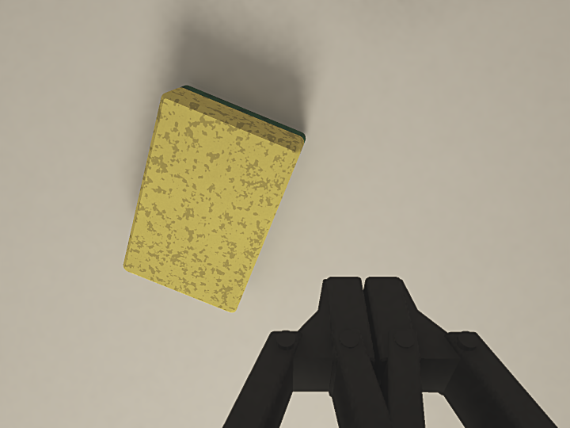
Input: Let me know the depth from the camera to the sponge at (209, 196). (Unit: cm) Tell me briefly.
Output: Approximately 17.5 cm.
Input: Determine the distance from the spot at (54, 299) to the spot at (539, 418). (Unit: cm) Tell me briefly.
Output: Estimated: 25 cm.
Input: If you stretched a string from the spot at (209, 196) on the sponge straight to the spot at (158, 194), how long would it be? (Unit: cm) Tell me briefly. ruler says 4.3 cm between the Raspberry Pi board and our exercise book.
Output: About 2.3 cm apart.
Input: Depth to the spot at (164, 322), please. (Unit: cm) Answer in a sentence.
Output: I'd say 24.1 cm.
